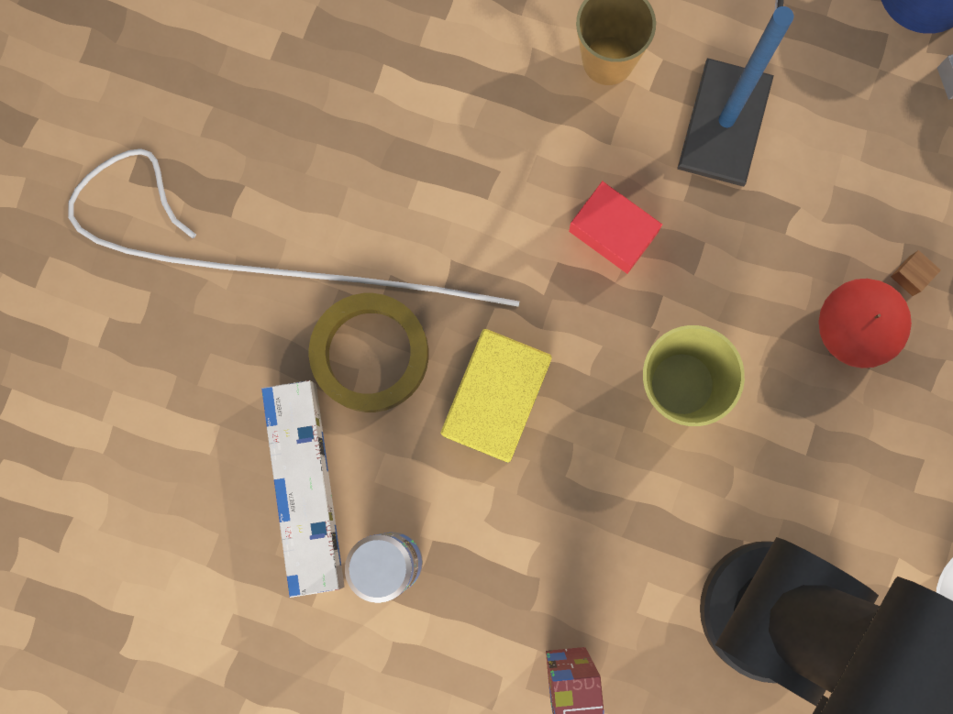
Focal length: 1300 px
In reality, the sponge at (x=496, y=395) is 7 cm wide.
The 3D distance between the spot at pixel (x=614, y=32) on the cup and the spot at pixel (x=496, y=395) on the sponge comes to 36 cm.
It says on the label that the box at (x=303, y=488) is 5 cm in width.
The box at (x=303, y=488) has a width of 5 cm.
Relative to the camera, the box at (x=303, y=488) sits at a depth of 121 cm.
